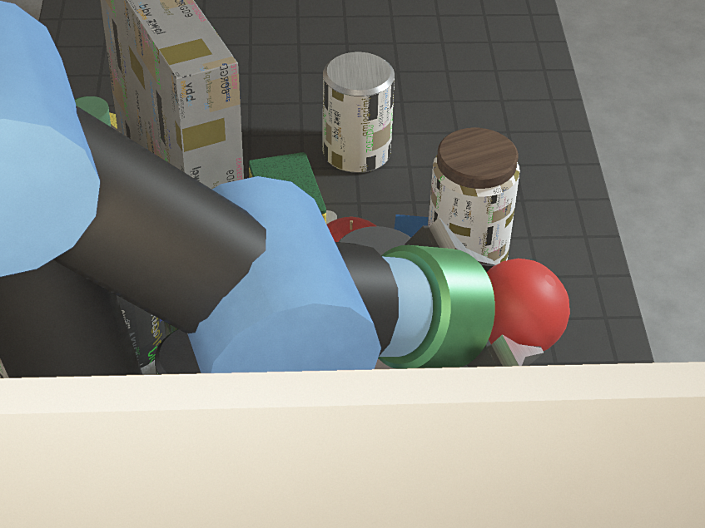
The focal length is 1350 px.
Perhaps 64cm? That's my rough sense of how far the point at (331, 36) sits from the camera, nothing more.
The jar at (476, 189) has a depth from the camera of 124cm.
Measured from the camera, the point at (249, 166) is 141cm away.
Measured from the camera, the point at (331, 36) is 163cm away.
